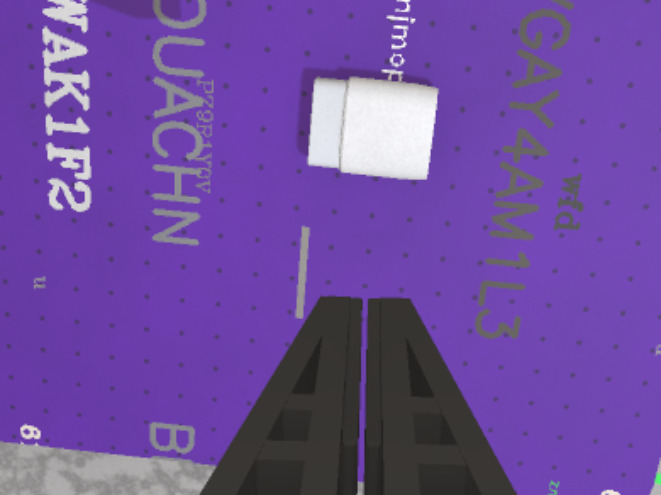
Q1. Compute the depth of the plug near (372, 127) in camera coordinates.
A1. Estimated at 21.9 cm.

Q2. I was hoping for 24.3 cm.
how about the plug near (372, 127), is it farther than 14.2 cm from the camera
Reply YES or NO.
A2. YES.

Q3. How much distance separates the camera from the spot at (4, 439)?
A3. I'd say 27.4 cm.

